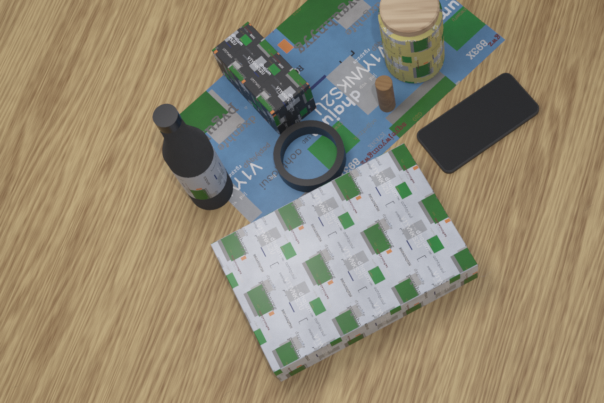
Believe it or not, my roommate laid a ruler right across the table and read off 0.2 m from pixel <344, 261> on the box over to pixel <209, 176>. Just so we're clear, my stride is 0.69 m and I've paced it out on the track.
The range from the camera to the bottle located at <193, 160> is 1.27 m.
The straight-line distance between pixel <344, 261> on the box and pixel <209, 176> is 0.2 m.
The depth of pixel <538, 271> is 1.31 m.
